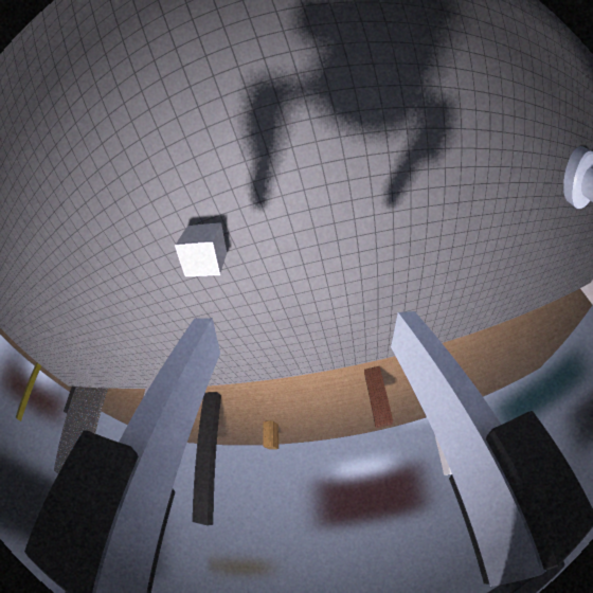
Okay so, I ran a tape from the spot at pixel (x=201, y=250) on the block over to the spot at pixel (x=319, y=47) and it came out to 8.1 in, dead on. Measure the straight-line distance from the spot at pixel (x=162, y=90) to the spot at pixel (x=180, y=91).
0.7 in
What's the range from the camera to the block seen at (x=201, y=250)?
8 in
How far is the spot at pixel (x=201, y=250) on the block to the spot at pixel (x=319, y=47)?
8.1 in
